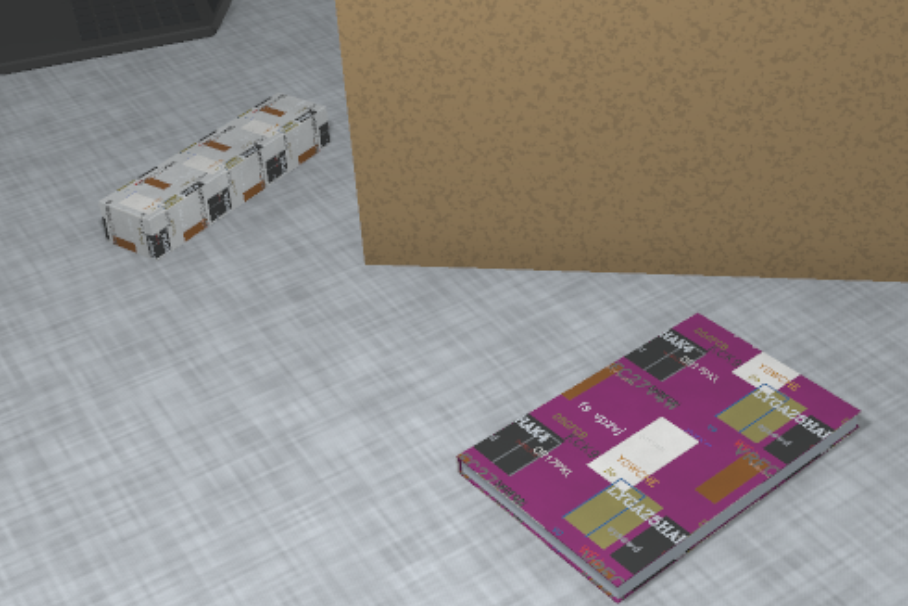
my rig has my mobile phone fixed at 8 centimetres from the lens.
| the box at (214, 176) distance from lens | 111 centimetres |
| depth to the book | 87 centimetres |
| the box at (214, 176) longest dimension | 20 centimetres |
